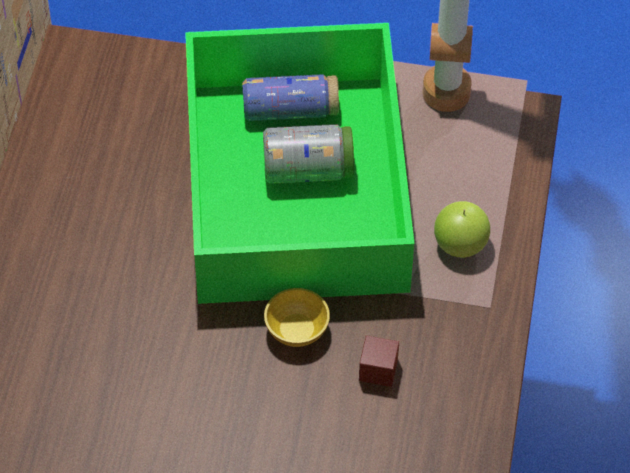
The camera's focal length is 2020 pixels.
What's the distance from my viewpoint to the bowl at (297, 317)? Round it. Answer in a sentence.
That's 2.8m.
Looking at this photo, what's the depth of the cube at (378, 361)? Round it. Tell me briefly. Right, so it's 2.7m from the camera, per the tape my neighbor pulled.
Based on your figure, 2.7m.
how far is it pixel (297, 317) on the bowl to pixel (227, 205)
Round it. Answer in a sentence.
I get 0.2m.
